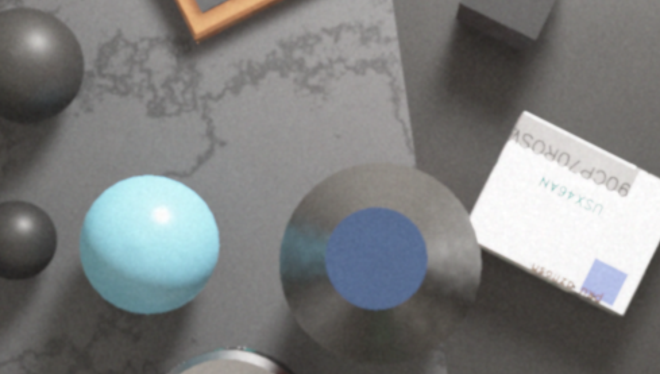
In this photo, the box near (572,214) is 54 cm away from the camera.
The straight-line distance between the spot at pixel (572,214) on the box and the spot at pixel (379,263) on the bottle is 23.2 cm.
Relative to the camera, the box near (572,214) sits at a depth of 54 cm.
